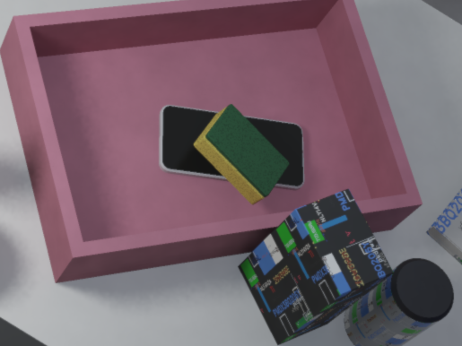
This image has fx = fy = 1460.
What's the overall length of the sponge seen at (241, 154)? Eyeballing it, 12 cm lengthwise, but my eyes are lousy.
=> 9 cm
